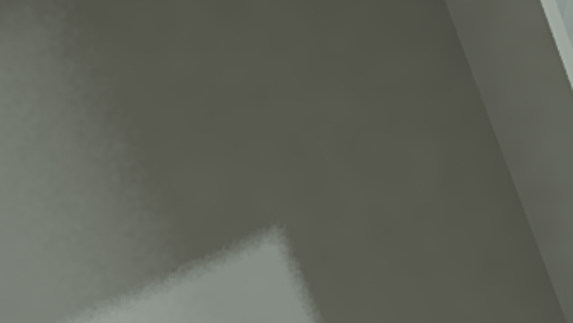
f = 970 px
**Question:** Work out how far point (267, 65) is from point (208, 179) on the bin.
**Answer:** roughly 3.8 centimeters

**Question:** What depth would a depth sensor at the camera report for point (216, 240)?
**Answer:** roughly 29.3 centimeters

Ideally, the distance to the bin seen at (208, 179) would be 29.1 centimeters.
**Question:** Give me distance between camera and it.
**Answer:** roughly 29 centimeters

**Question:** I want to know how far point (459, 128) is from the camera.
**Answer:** roughly 30 centimeters

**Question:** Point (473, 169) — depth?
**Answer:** roughly 30.2 centimeters

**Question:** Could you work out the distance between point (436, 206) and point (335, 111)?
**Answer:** roughly 4.4 centimeters

